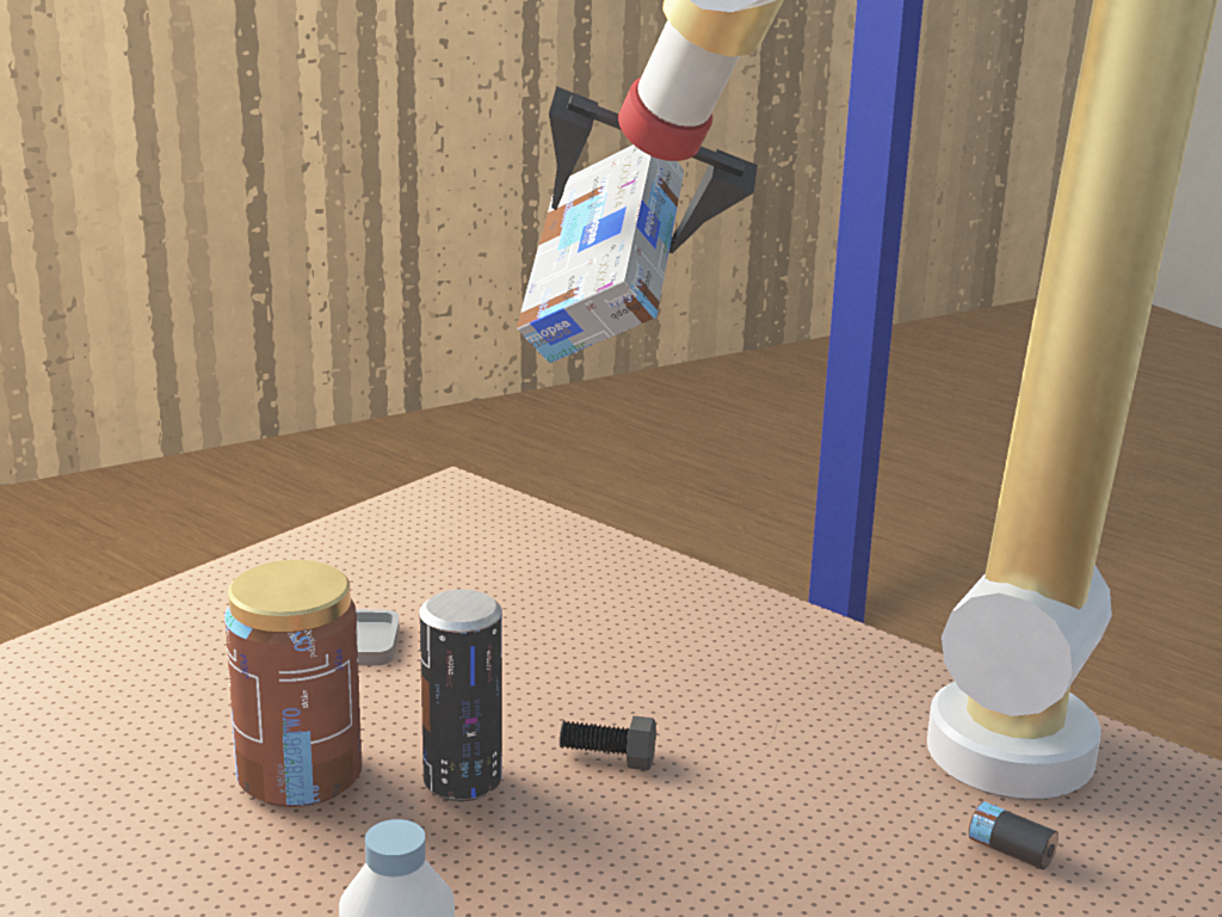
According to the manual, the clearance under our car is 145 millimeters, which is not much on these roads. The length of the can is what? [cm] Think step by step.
Depth ≈ 107.2 cm
Edges: (461, 590), (461, 800)
Apparent span = 800 - 590 = 210 px
Focal length ≈ 1640 px
Physical span = depth * apparent span / focal length = 107.2 * 210 / 1640 = 13.7 cm
